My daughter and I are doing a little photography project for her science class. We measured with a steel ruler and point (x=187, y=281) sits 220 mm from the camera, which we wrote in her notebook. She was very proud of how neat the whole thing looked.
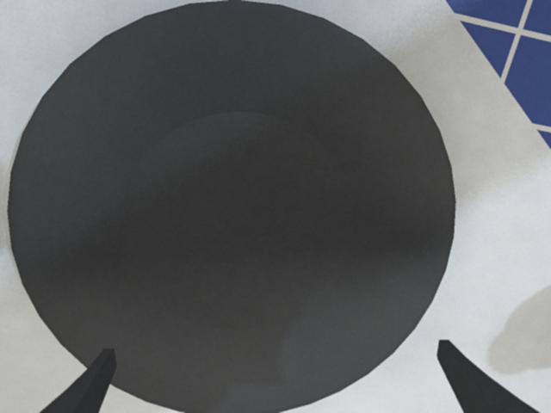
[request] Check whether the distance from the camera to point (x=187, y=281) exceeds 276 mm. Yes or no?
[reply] No.
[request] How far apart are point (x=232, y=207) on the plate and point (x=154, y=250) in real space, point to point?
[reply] 45 mm.
